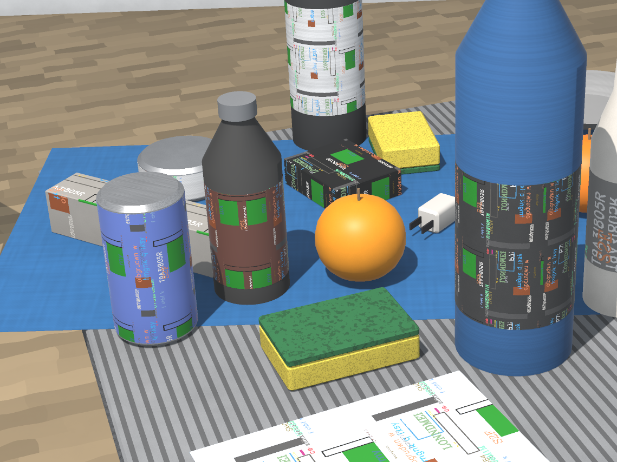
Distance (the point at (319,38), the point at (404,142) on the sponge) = 13 cm.
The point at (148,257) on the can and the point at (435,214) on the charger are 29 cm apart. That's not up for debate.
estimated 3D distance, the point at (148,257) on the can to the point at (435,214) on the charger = 29 cm.
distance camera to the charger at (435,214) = 115 cm.
